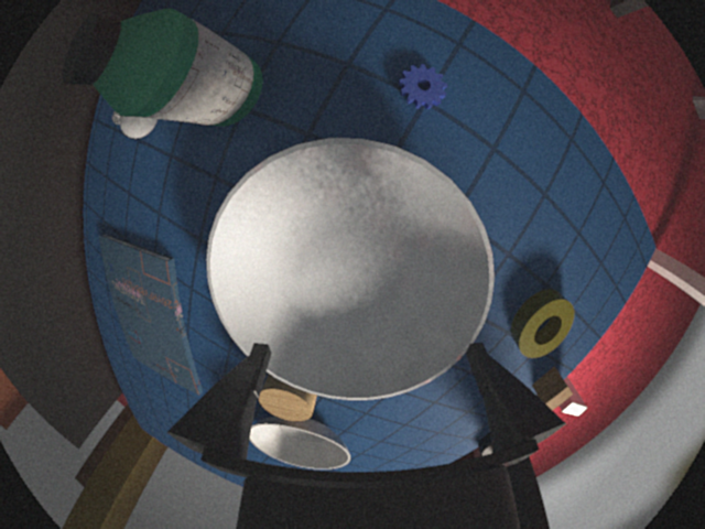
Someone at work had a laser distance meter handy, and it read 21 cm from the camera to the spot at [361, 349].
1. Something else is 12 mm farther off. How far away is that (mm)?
That comes to 222 mm.
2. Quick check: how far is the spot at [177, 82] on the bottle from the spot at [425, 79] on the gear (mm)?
In the real scene, the spot at [177, 82] on the bottle and the spot at [425, 79] on the gear are separated by 147 mm, point to point.
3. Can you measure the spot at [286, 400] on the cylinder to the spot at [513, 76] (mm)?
Measured in 3D, the distance from the spot at [286, 400] on the cylinder to the spot at [513, 76] is 352 mm.
